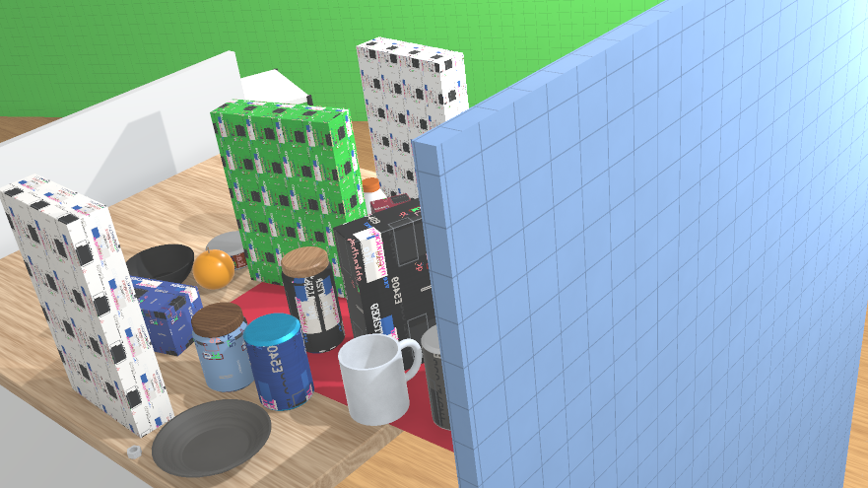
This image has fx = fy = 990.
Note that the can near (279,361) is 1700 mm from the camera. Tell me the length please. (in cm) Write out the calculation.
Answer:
Distance = 170.0 cm (from the question)
Edge pixels: (267, 315), (291, 410)
Apparent span = √((291 − 267)² + (410 − 315)²) = 98 px
Physical span = distance × apparent span / focal length = 170.0 × 98 / 990 = 16.8 cm
